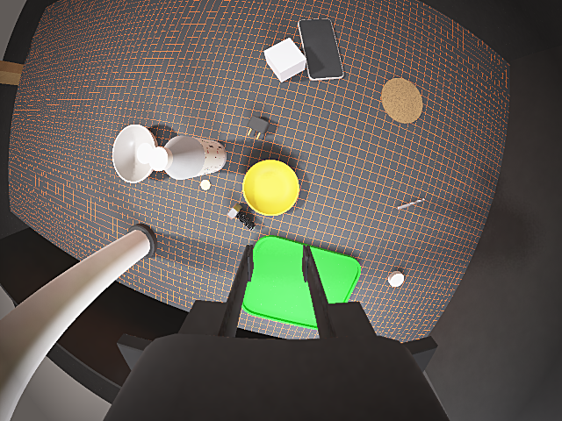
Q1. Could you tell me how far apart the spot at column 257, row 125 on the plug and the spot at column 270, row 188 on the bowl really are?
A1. Around 12.6 centimetres, point to point.

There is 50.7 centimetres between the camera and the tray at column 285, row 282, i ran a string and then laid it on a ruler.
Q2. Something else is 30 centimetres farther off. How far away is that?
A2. That comes to 80.7 centimetres.

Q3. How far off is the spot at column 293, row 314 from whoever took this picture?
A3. That's 52.8 centimetres.

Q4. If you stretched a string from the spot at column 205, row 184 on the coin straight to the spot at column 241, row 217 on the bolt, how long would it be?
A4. I get 10.4 centimetres.

